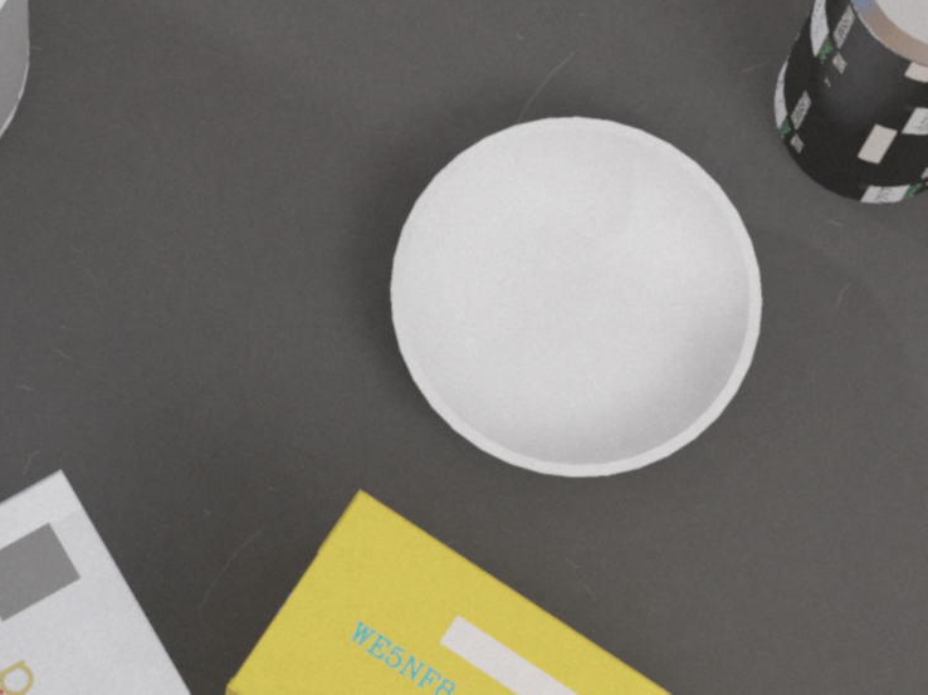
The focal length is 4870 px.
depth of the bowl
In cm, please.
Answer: I'd say 130 centimeters.
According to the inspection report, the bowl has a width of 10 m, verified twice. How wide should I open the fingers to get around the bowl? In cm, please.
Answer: Roughly 10 centimeters. The 10 m figure must have the wrong number or unit.
